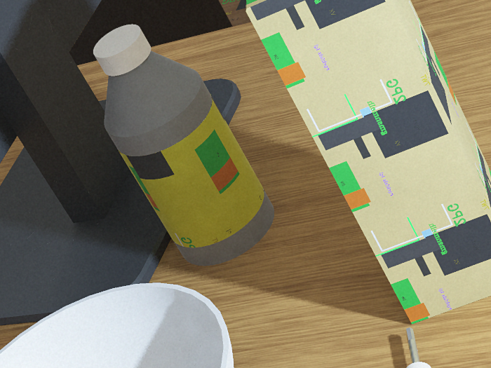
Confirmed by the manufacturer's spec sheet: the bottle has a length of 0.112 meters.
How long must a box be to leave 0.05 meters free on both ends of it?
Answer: 0.212 meters
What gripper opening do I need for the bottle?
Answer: roughly 0.045 meters
